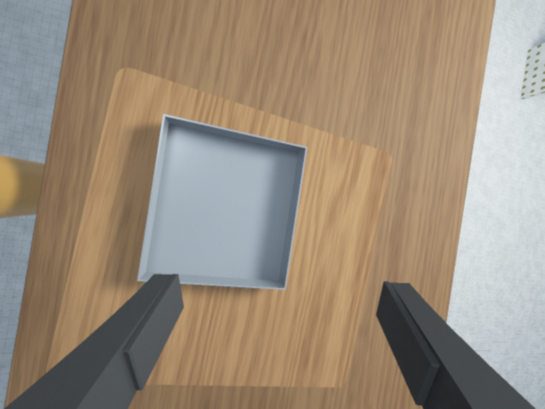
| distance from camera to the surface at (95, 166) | 308 mm |
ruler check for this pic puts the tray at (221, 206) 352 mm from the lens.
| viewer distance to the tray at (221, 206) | 352 mm |
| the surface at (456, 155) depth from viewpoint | 468 mm |
